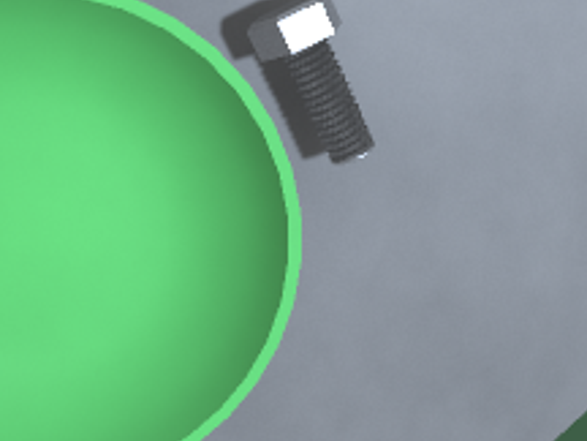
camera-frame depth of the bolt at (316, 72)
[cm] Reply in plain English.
I'd estimate 18.7 cm.
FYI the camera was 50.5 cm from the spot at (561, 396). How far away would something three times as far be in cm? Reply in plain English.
Going by the figure you gave, it's 151.5 cm.
